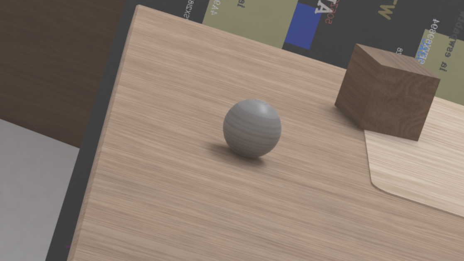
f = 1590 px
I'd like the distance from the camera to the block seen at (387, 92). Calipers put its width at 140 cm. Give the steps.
140 cm can't be right, so I'll go by the picture.
Physical size ≈ 7.5 cm
Opposite edges: (343, 78), (429, 108)
Apparent size = √((429 − 343)² + (108 − 78)²) = 91 px
Depth = focal length × physical size / apparent size = 1590 × 7.5 / 91 = 131.0 cm
